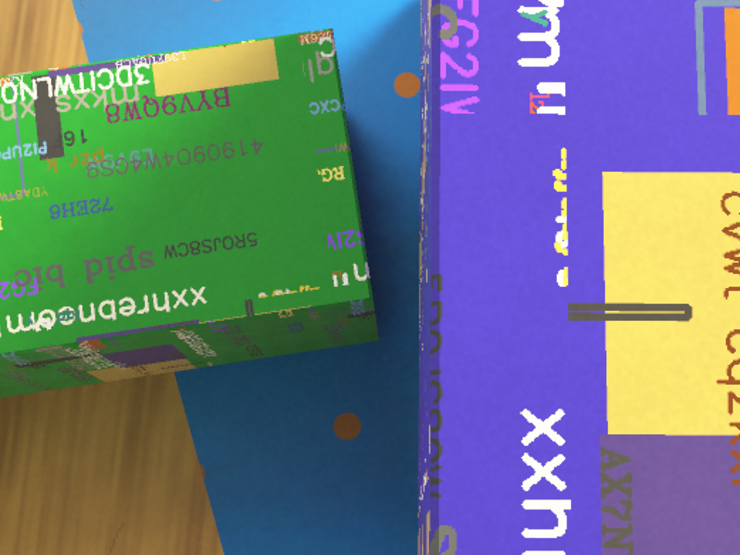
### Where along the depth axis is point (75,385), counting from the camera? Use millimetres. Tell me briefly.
About 429 mm from the camera.

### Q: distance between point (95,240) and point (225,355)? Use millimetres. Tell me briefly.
Looks like 64 mm.

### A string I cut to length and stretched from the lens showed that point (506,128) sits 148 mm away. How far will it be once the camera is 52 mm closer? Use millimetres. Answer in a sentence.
Going by the figure you gave, it's 96 mm.

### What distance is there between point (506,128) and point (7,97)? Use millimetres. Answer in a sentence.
I get 271 mm.

